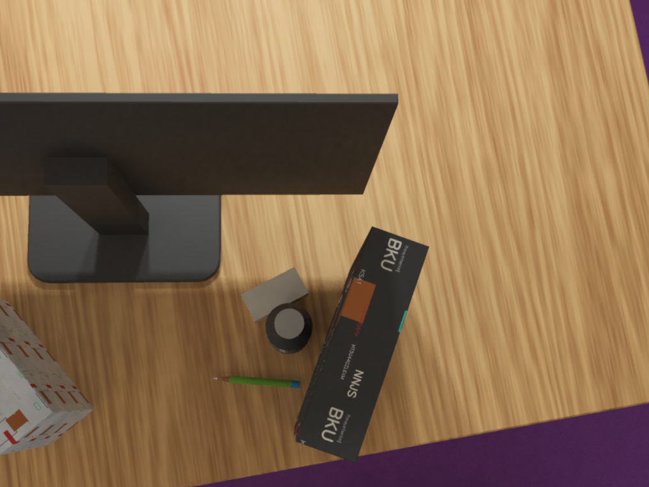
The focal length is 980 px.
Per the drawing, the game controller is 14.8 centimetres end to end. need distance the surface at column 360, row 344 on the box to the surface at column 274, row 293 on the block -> 28.2 centimetres
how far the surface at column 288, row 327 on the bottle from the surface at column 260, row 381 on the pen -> 14.9 centimetres
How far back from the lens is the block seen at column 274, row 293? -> 110.9 centimetres
